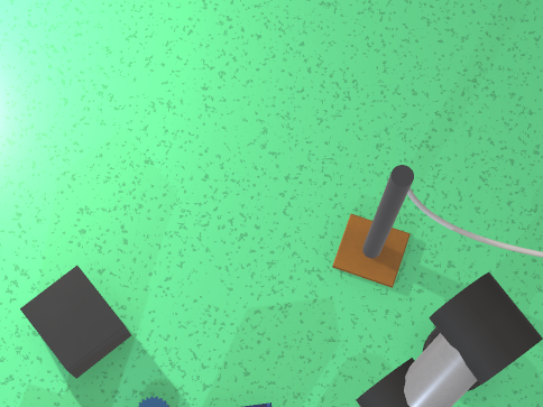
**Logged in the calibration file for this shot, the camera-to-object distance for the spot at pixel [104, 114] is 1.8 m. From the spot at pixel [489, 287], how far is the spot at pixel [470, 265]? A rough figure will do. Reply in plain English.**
0.59 m

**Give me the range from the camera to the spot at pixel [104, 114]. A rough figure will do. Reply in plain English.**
That's 1.8 m.

